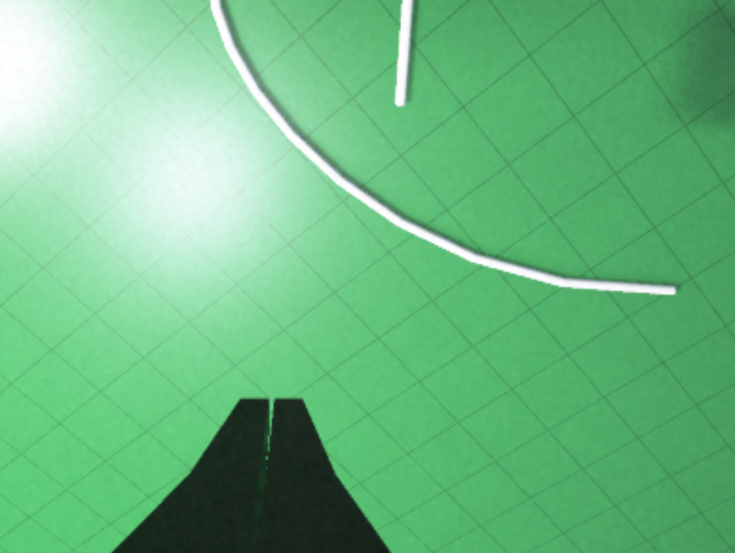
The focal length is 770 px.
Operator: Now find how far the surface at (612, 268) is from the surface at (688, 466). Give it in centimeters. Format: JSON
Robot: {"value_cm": 10.6}
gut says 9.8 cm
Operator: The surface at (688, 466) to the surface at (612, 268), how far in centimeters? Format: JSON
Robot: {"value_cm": 10.6}
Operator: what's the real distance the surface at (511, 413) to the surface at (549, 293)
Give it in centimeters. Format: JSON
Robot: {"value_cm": 5.8}
